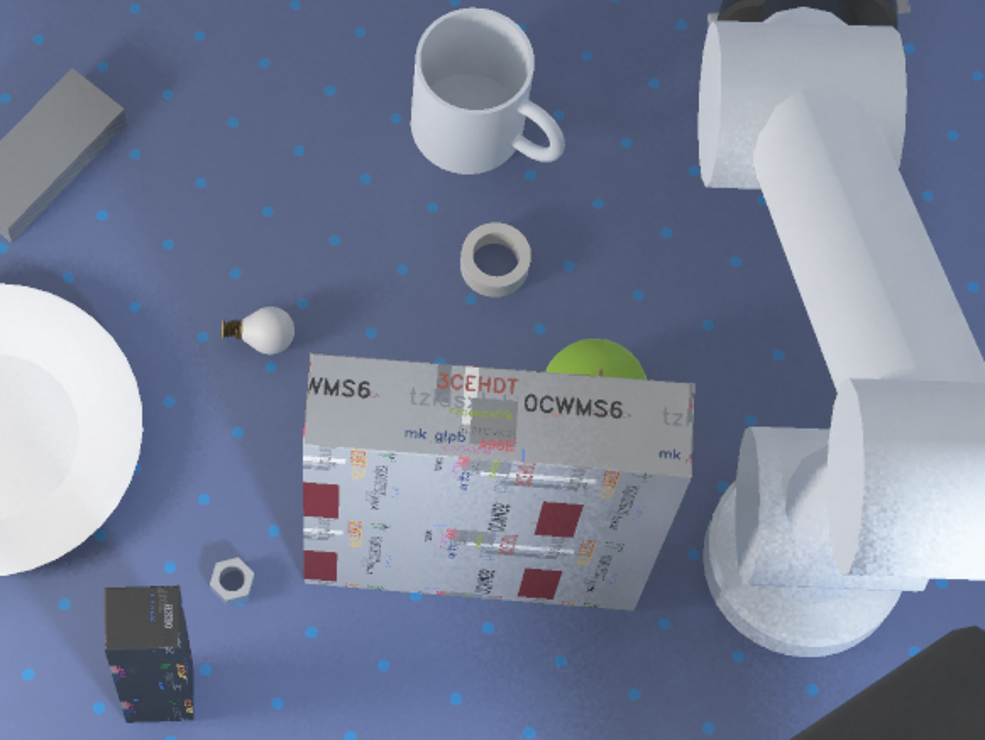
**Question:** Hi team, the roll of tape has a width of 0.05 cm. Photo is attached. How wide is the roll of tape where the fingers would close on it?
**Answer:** About 0.05 metres, going by the photo. Is 0.05 cm a typo?

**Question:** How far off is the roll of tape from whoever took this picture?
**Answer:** about 1.8 metres

